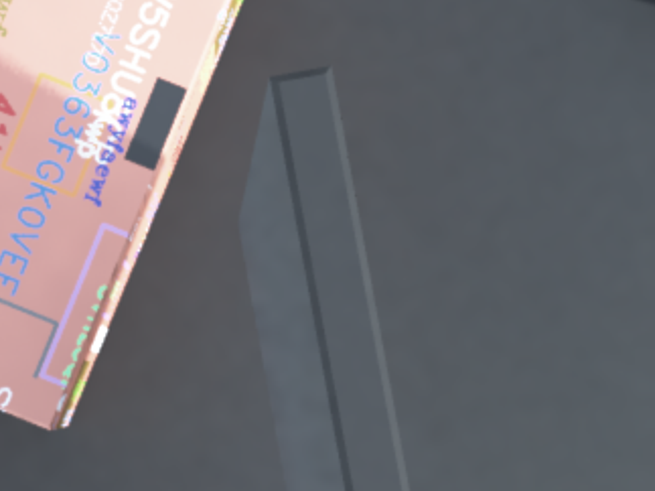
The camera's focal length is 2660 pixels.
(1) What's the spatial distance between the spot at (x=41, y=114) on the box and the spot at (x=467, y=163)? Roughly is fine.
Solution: roughly 5 inches
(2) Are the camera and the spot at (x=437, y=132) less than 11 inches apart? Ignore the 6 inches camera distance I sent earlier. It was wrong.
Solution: no
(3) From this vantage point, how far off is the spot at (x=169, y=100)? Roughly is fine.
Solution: roughly 26 inches
